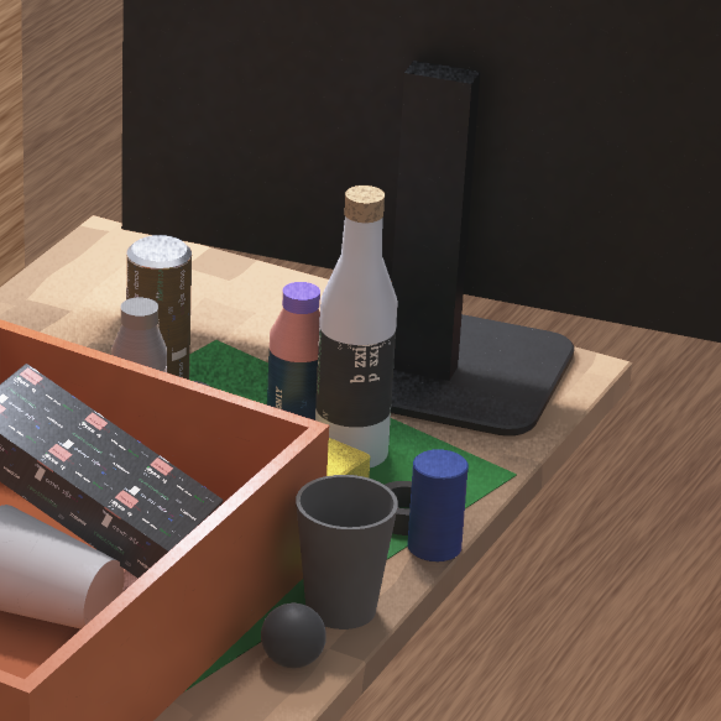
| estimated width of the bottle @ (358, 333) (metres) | 0.06 |
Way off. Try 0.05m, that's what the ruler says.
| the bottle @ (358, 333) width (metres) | 0.05 |
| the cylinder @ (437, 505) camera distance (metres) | 1.97 |
